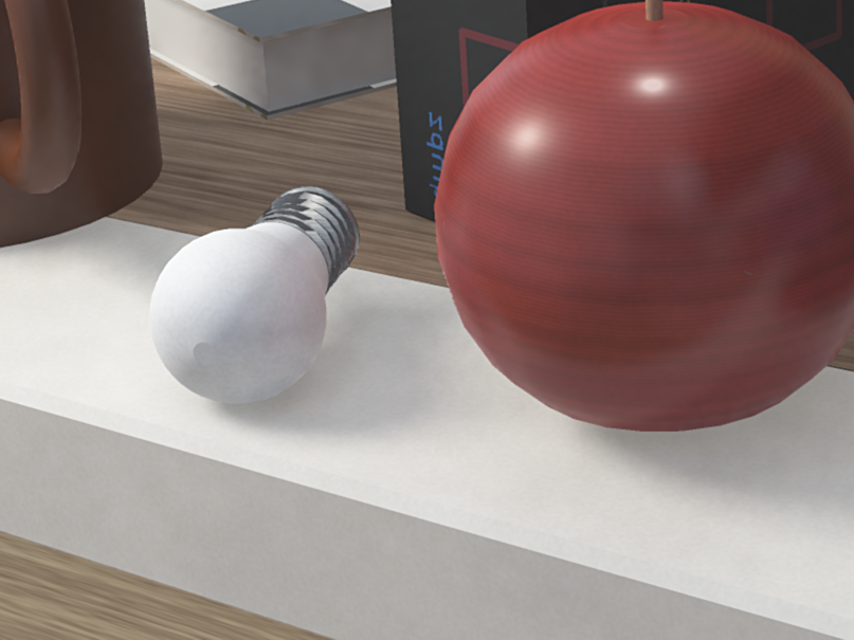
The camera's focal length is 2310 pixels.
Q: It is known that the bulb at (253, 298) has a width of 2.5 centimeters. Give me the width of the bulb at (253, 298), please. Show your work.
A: True size = 2.5 cm (as stated)
There's nothing to calculate: the width is 2.5 cm.
